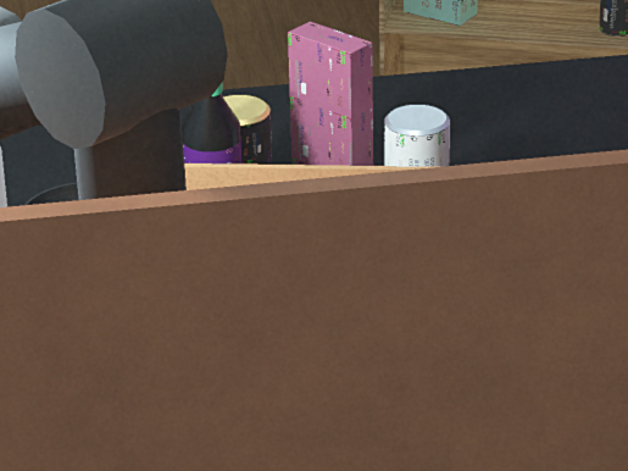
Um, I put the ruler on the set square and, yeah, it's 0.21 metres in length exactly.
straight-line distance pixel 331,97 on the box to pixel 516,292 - 0.94 metres
